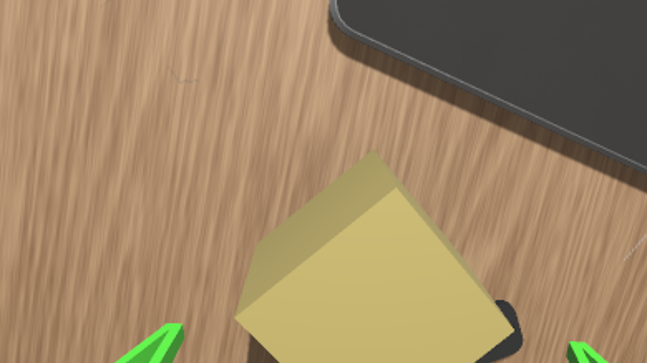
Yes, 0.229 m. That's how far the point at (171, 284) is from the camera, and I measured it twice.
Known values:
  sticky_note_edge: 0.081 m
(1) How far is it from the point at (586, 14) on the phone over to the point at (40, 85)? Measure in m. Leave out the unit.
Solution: 0.21
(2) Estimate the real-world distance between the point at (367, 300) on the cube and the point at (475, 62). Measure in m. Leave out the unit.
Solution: 0.1
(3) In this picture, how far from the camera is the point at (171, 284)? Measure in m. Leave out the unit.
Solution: 0.229
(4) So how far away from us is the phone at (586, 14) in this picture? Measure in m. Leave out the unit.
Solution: 0.193
